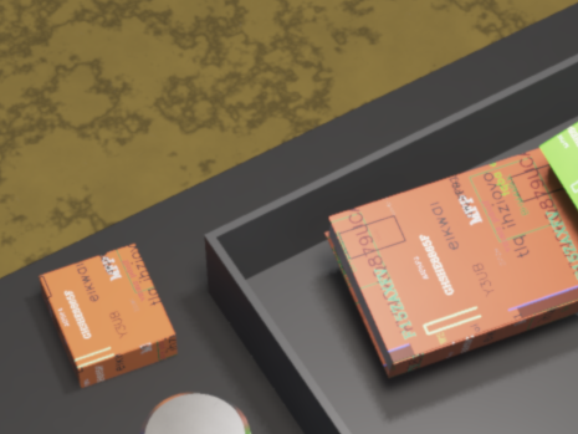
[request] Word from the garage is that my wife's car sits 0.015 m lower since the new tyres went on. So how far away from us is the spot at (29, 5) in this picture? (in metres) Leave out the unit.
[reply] 3.18
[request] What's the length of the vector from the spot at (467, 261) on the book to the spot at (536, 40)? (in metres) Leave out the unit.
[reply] 0.27
